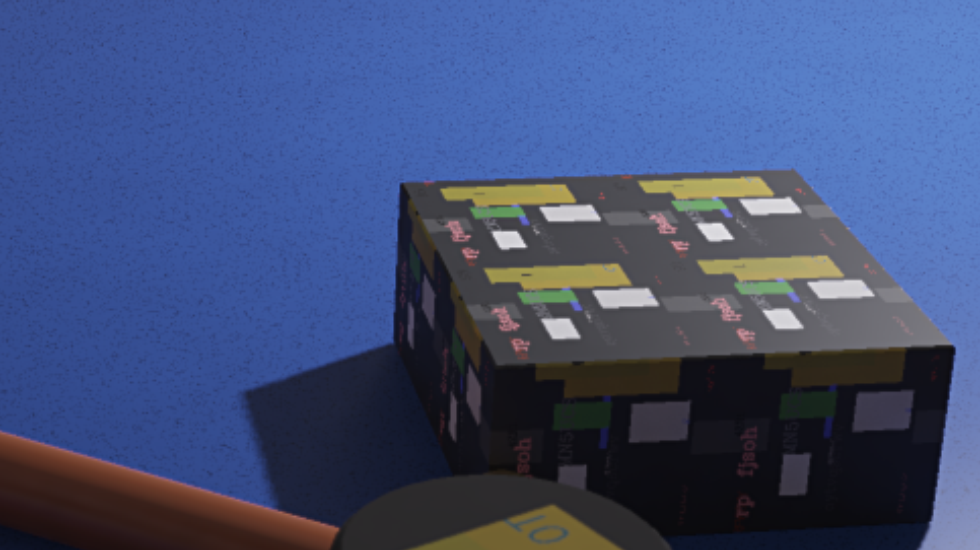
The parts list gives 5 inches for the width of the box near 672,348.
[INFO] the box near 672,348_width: 5 inches
